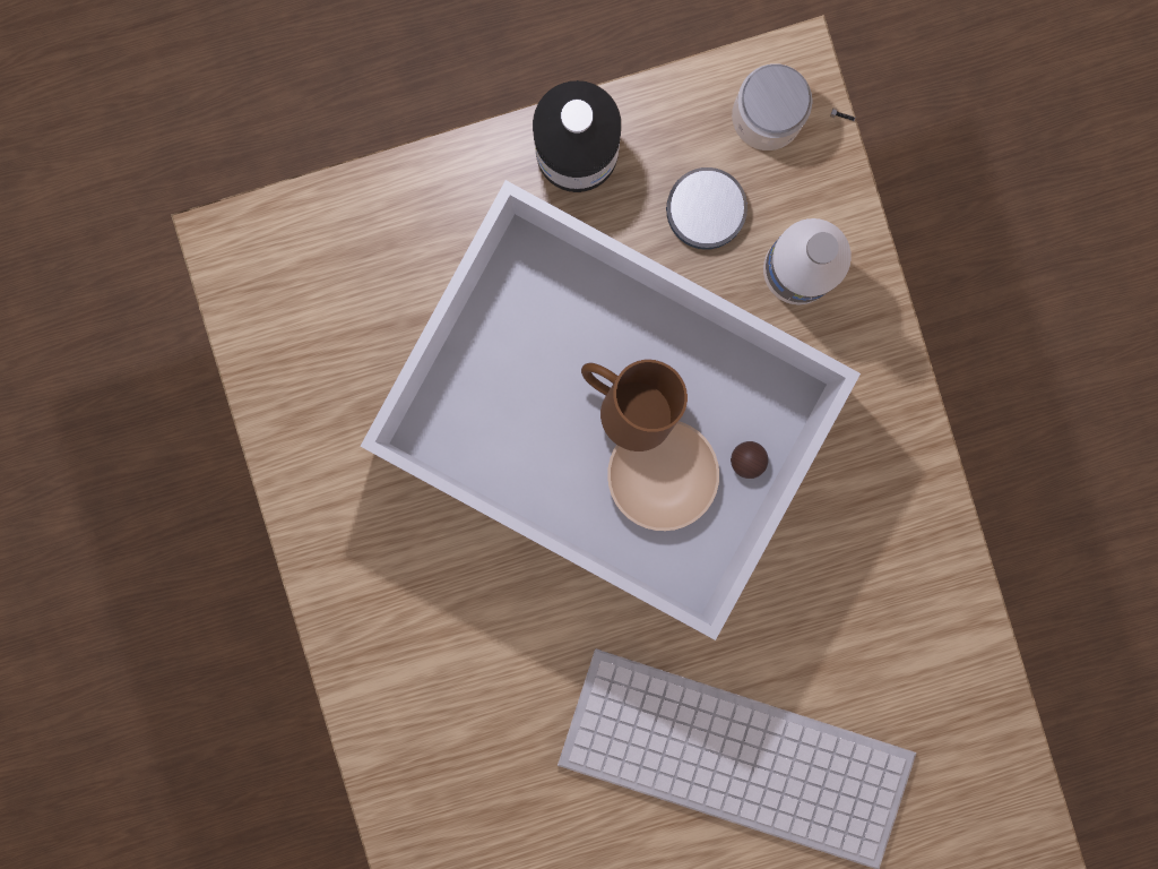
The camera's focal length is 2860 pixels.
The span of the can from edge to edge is 0.09 metres.
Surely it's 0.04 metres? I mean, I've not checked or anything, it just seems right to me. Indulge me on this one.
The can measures 0.09 metres across.
